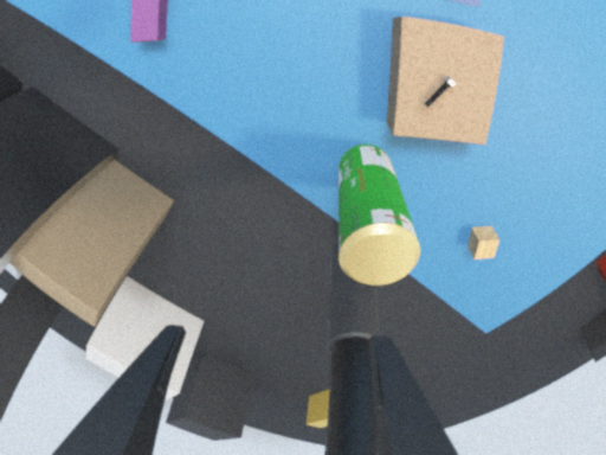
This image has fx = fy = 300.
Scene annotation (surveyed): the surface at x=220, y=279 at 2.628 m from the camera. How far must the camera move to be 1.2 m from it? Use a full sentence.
That would be 1.428 m.

